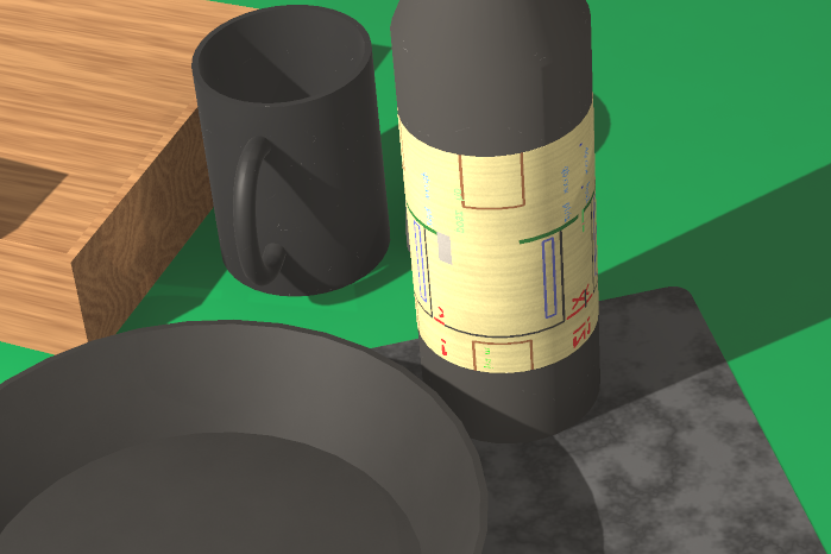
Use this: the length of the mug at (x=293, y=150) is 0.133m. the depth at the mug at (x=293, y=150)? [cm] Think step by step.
Physical size = 13.3 cm (as stated)
Opposite edges: (276, 6), (305, 295)
Size in pixels = sqrt((305 - 276)^2 + (295 - 6)^2) = 290 px
Focal length: about 2350 px
Distance = focal length * physical size / size in pixels = 2350 * 13.3 / 290 = 107.8 cm
